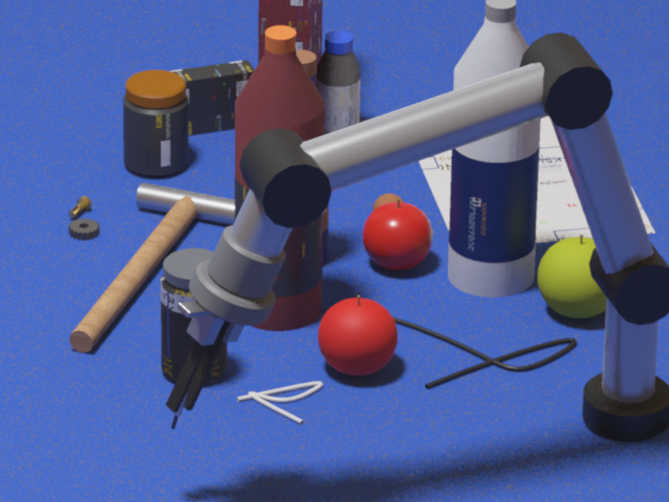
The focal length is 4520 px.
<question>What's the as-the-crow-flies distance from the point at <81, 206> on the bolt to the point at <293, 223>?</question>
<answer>Approx. 0.66 metres</answer>
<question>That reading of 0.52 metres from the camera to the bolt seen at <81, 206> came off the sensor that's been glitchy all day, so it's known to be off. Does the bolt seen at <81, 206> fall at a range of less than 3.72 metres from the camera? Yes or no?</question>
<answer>No</answer>
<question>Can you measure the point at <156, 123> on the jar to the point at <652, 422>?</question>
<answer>Approx. 0.71 metres</answer>
